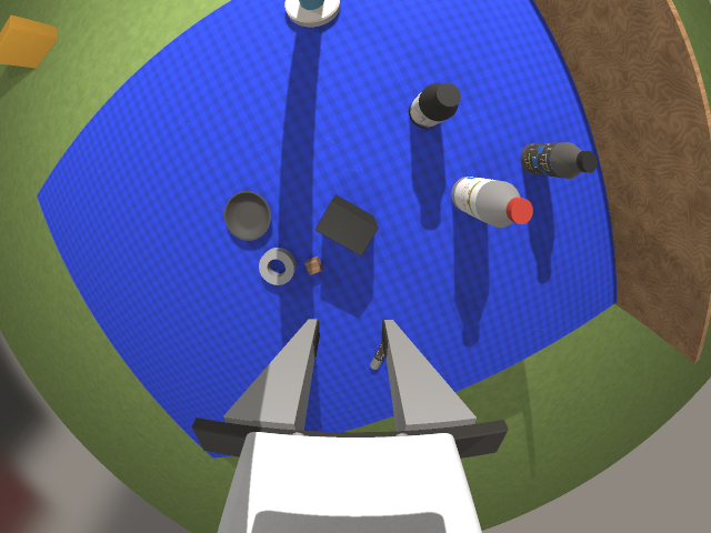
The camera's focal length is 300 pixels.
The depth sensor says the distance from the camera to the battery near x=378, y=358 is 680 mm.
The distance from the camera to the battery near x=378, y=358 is 680 mm.
